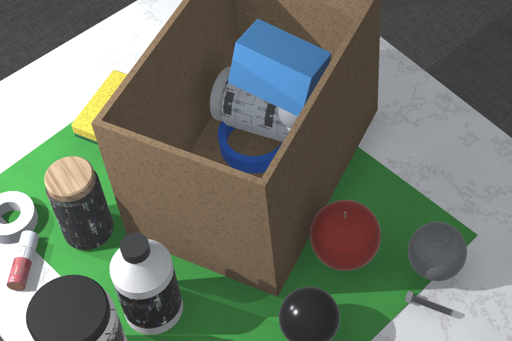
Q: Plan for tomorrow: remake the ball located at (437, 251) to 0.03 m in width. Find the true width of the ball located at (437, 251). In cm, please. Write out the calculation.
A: Distance from the camera ≈ 114.2 cm
Endpoints: (416, 230), (458, 272)
Span in pixels = √((458 − 416)² + (272 − 230)²) = 59 px
Focal length ≈ 1020 px
Physical span = distance from the camera × span in pixels ÷ focal length = 114.2 × 59 ÷ 1020 = 6.6 cm
